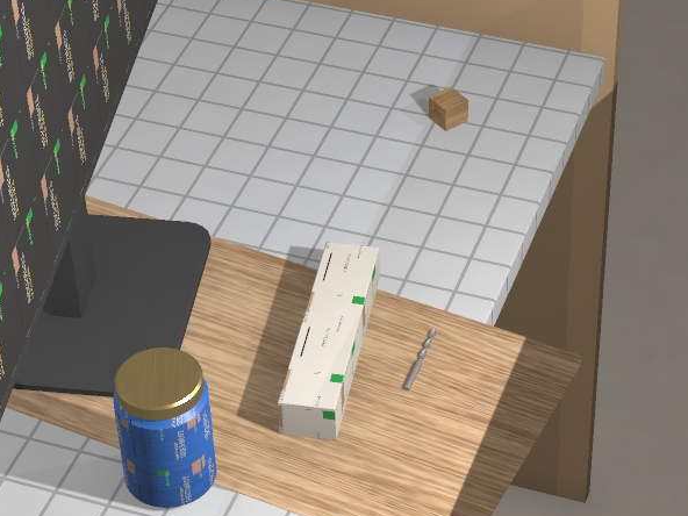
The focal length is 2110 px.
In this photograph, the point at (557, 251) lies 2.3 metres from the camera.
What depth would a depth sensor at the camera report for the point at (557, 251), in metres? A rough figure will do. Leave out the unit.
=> 2.3
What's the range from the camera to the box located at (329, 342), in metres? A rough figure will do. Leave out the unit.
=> 1.8
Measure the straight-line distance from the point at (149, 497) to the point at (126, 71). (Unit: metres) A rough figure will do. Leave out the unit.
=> 0.4
